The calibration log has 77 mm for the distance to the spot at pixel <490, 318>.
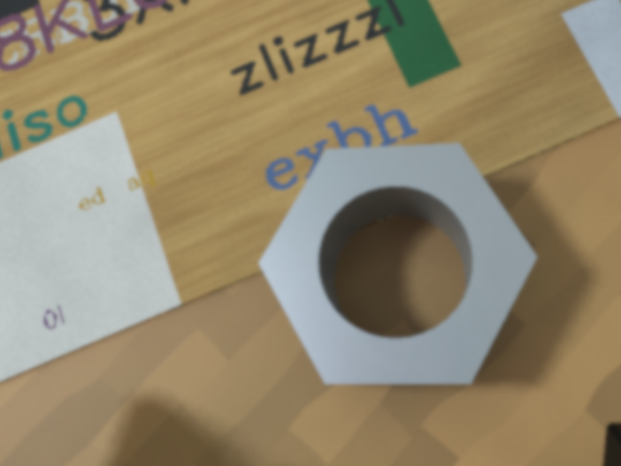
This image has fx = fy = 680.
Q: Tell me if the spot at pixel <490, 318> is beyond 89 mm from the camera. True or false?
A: False.
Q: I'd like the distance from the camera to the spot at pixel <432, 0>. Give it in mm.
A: About 103 mm.
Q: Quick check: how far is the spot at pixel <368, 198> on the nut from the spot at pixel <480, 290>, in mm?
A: About 18 mm.
